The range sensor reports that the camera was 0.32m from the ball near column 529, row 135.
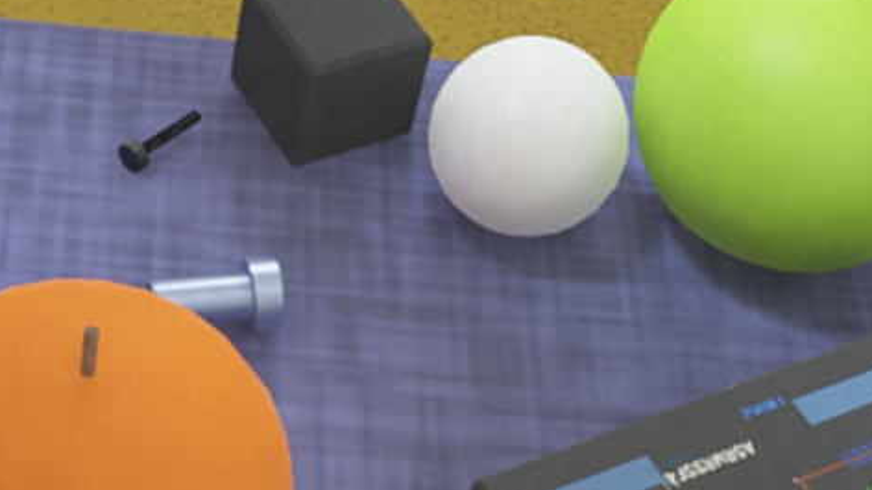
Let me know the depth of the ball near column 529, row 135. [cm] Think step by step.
Distance from the camera = 32.0 cm (your figure)
So the depth is 32.0 cm.
